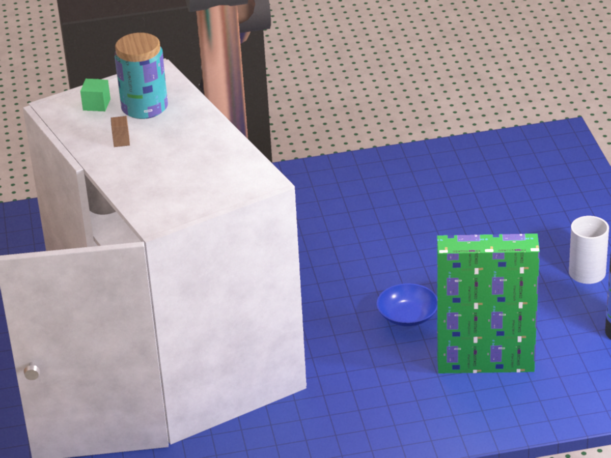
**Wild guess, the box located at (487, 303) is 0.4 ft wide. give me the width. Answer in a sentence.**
The width of the box located at (487, 303) is 0.6 ft.

